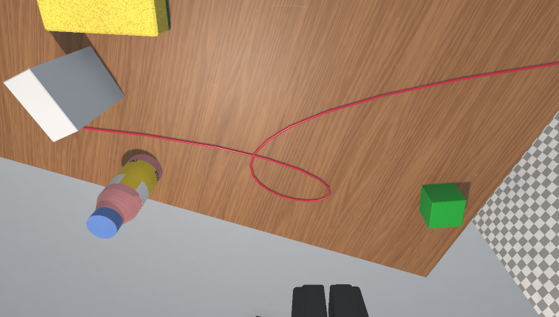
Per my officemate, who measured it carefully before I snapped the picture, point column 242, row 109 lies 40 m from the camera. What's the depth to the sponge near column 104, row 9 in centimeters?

~32 centimeters

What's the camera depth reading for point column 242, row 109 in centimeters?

About 40 centimeters, going by the photo. Is 40 m a typo?

